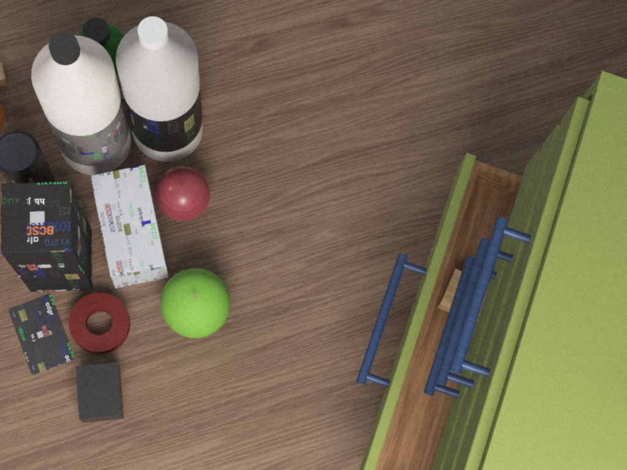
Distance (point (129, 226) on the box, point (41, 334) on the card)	17.3 cm
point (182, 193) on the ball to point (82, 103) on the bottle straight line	20.9 cm
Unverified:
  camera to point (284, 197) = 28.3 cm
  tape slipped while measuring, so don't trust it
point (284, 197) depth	160.4 cm
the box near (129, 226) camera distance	150.8 cm
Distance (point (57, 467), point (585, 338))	67.4 cm
